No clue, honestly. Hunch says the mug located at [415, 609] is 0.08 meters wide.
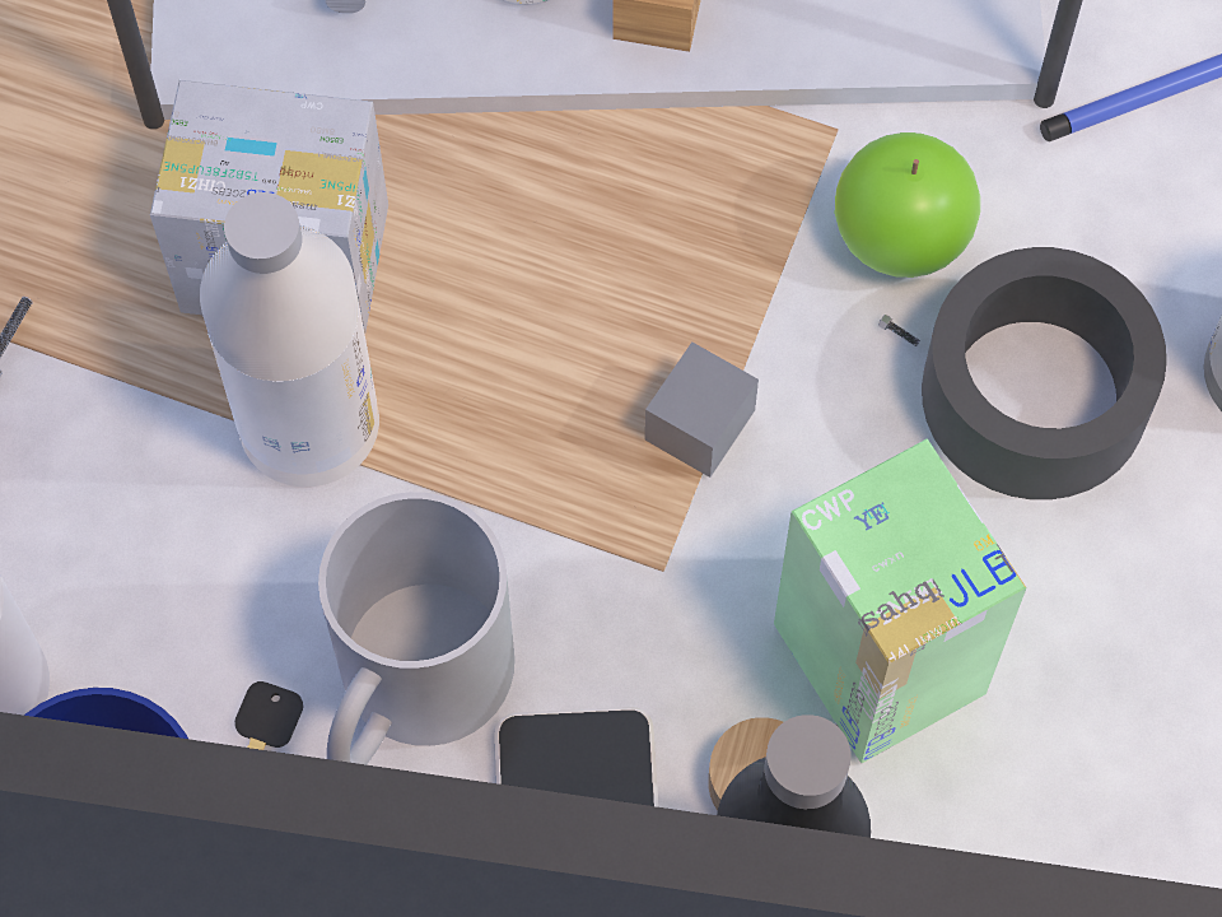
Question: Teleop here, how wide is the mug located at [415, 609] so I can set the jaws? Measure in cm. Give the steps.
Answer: Depth: about 117.4 cm
Opposite edges: (328, 630), (511, 622)
Size in pixels = sqrt((511 - 328)^2 + (630 - 622)^2) = 183 px
Focal length: about 2840 px
True size = depth * size in pixels / focal length = 117.4 * 183 / 2840 = 7.6 cm
